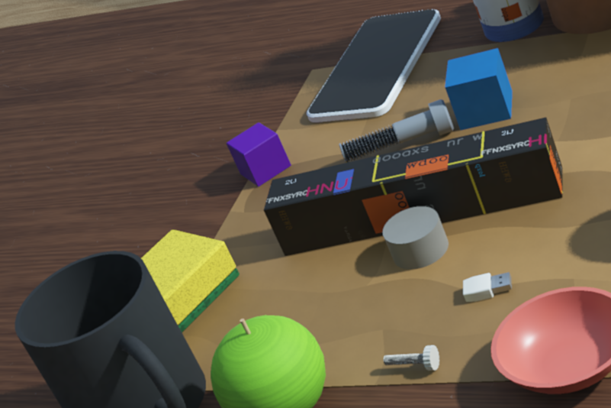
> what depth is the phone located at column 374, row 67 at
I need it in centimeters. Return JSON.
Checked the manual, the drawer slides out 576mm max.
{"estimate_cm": 112.3}
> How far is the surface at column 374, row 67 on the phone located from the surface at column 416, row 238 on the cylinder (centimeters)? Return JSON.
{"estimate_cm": 27}
